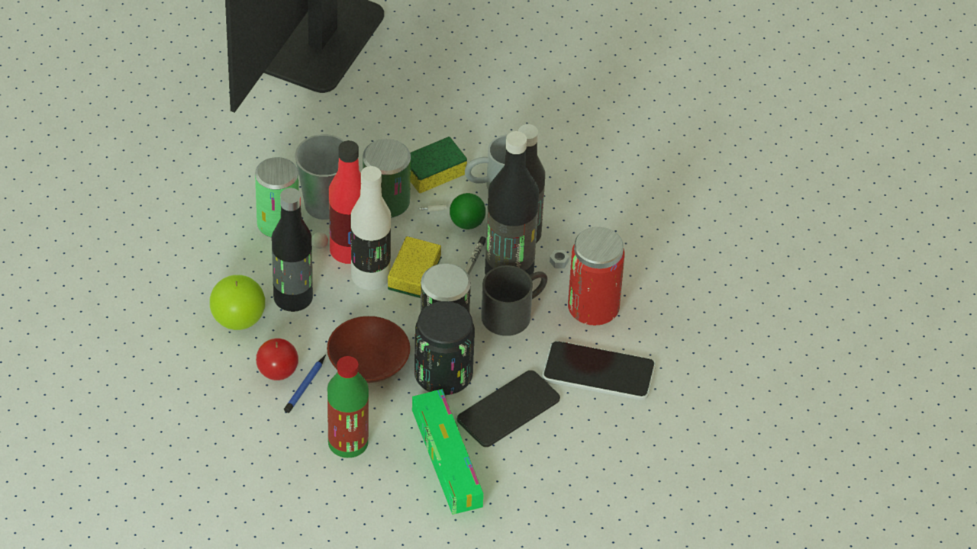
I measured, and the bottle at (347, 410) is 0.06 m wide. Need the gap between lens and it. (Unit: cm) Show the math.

Actual span = 6.0 cm (as stated)
Endpoints: (327, 407), (368, 407)
Apparent span = 368 − 327 = 41 px
Focal length ≈ 3170 px
Distance = focal length × actual span / apparent span = 3170 × 6.0 / 41 = 463.9 cm
